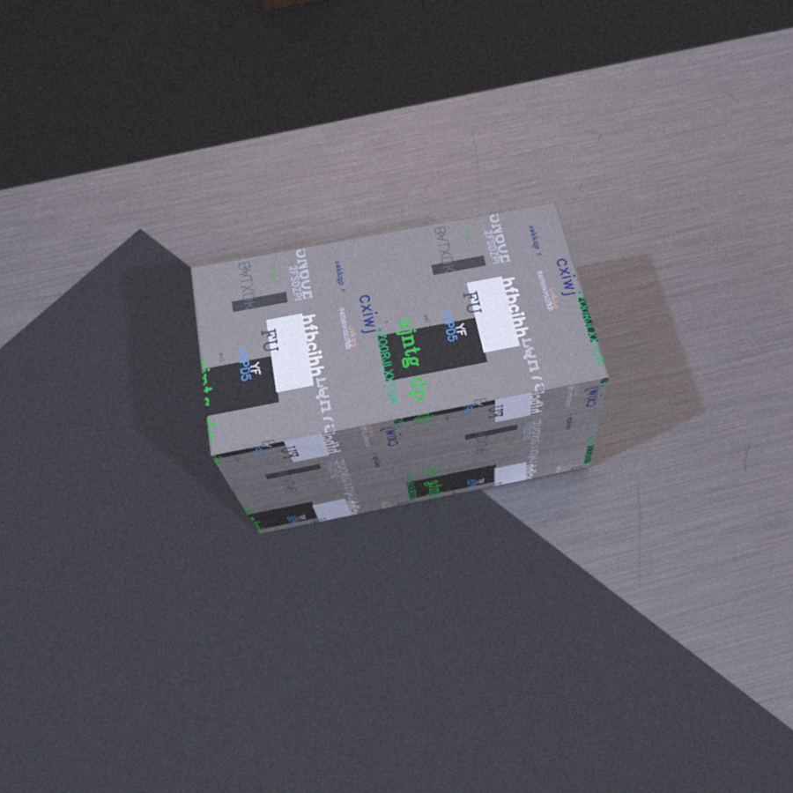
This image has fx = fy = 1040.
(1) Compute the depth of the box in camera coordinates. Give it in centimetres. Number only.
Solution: 32.4
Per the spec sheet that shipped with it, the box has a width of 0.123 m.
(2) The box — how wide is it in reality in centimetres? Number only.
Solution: 12.3
